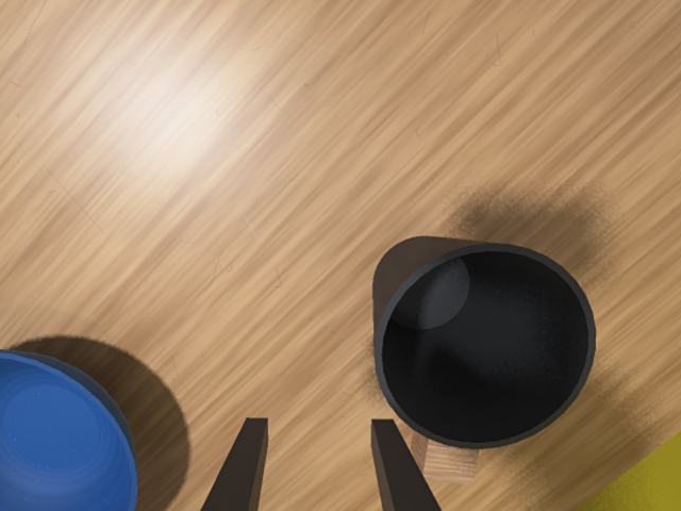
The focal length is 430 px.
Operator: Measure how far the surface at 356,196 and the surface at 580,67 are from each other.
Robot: 14.1 centimeters
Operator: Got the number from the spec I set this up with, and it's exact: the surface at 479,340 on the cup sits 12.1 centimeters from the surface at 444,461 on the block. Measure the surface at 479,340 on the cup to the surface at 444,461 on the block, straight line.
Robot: 12.1 centimeters
